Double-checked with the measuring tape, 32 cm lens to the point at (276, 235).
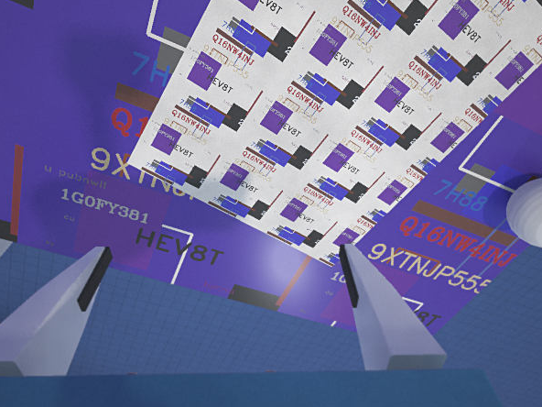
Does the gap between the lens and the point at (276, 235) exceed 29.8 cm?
Yes
